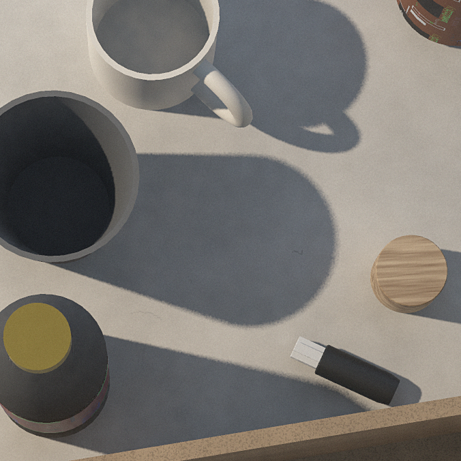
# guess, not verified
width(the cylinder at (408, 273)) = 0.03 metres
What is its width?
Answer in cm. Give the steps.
Depth ≈ 139.2 cm
Opposite edges: (381, 303), (435, 244)
Size in the image = sqrt((435 - 381)^2 + (303 - 244)^2) = 80 px
Focal length ≈ 2690 px
Real size = depth * size in the image / focal length = 139.2 * 80 / 2690 = 4.1 cm
